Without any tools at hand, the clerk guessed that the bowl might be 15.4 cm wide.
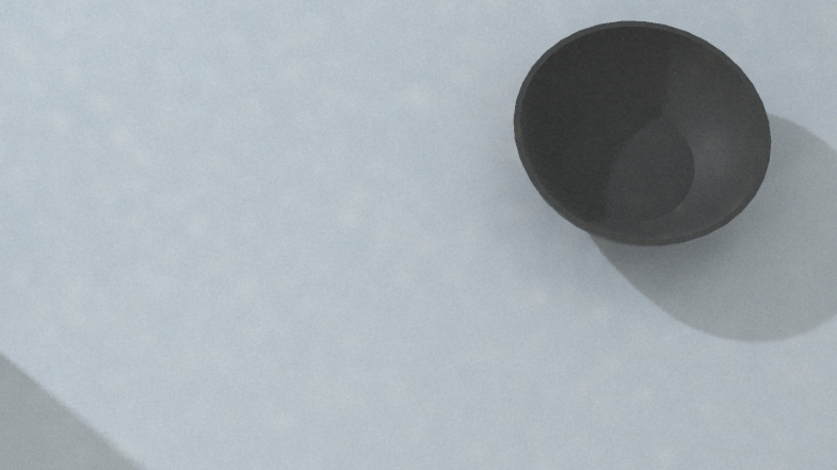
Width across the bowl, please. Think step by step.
Distance from the camera ≈ 99.3 cm
Edges: (514, 134), (770, 134)
Span in the image = 770 - 514 = 256 px
Focal length ≈ 2190 px
True span = distance from the camera × span in the image / focal length = 99.3 × 256 / 2190 = 11.6 cm
